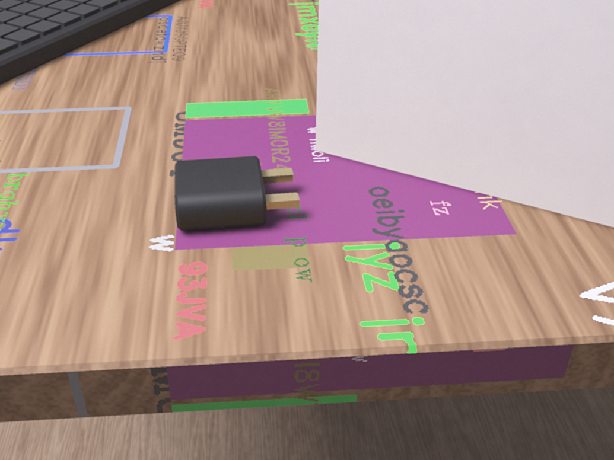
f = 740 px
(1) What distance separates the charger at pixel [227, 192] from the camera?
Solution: 32.7 cm
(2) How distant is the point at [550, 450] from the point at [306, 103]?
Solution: 88.4 cm
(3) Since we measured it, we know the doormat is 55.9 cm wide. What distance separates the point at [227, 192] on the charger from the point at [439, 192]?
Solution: 10.6 cm
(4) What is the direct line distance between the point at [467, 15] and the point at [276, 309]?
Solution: 15 cm
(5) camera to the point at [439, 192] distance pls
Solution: 36.3 cm
